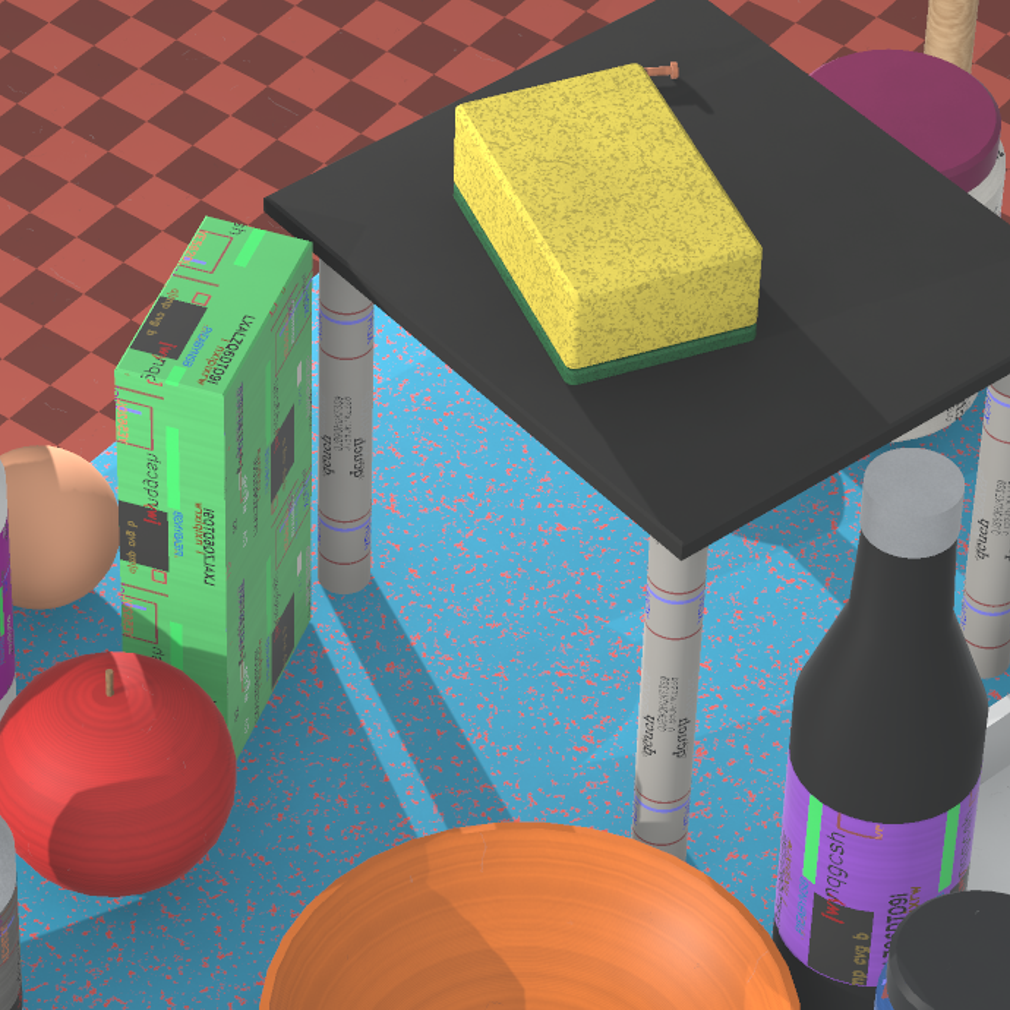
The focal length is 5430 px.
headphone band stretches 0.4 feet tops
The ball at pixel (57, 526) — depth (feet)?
6.1 feet
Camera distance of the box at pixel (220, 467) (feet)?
5.7 feet
